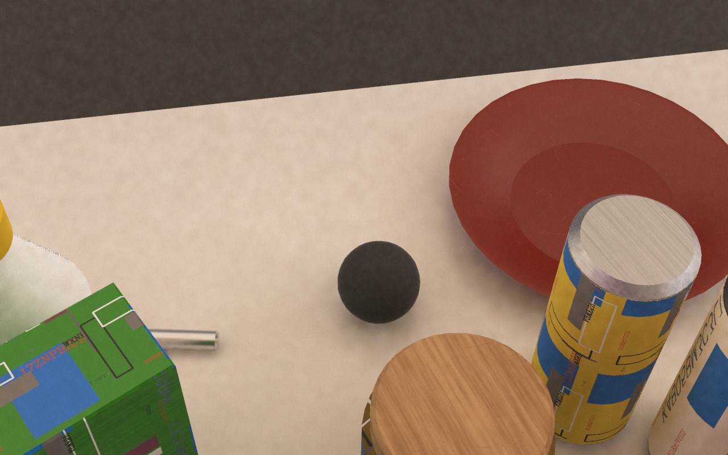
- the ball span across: 4.2 centimeters
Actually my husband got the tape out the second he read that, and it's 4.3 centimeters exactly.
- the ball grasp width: 4.3 centimeters
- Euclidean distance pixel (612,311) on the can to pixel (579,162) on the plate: 22.2 centimeters
